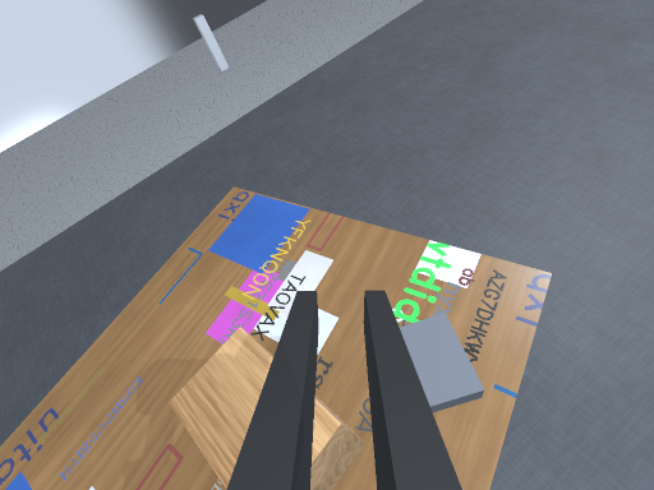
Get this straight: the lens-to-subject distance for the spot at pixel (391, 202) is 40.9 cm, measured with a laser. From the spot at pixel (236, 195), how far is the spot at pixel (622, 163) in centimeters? 46.7 cm
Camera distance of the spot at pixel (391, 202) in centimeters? 40.9 cm
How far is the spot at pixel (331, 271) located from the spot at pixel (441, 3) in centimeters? 67.2 cm
